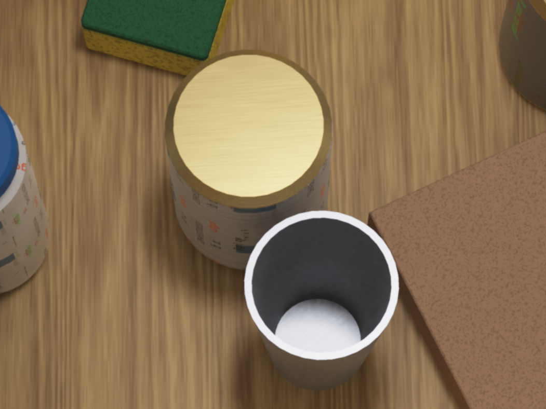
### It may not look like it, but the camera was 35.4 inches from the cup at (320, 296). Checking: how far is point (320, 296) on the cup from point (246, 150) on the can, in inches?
I get 3.6 inches.

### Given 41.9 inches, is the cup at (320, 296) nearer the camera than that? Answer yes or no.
yes

